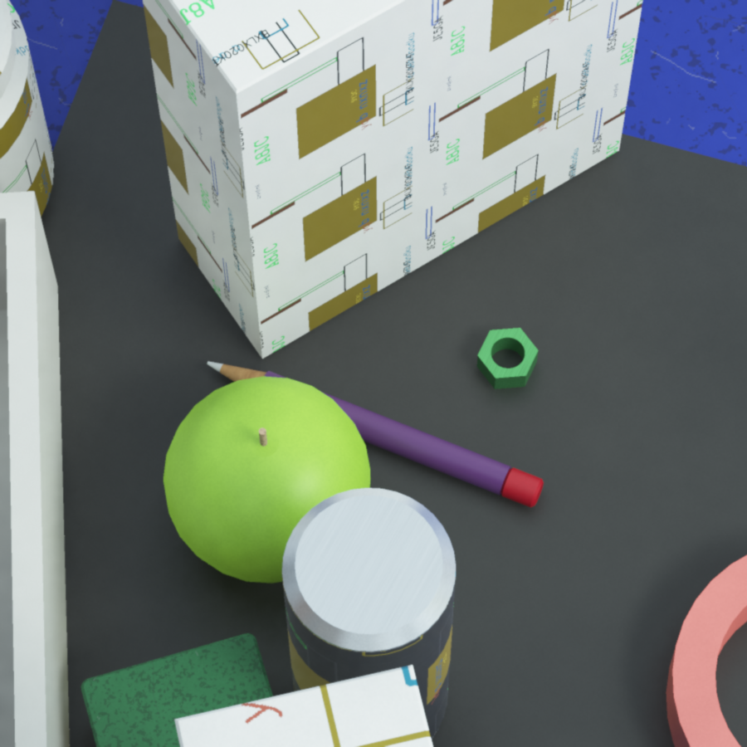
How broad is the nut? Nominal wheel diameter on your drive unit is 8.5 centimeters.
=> Around 2.2 centimeters across.
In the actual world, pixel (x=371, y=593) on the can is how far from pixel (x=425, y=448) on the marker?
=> ~15.9 centimeters
